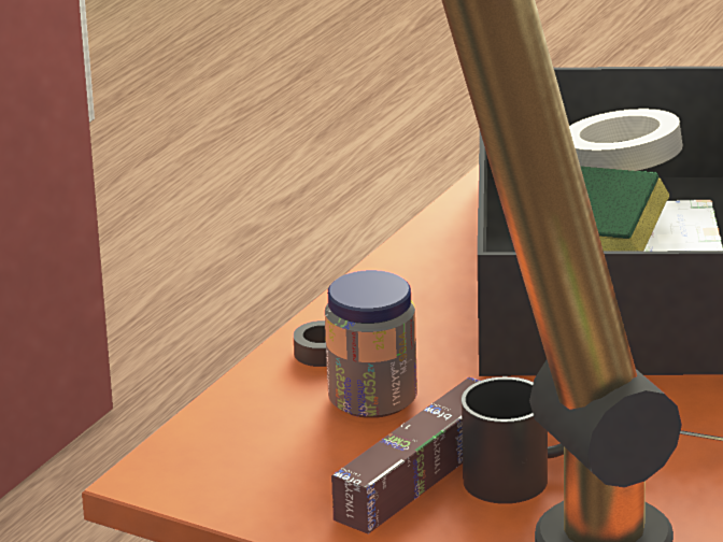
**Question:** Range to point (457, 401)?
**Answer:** 8.3 feet

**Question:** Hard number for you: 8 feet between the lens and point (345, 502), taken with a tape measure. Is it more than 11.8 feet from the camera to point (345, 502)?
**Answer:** no

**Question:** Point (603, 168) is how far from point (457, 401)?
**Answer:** 1.1 feet

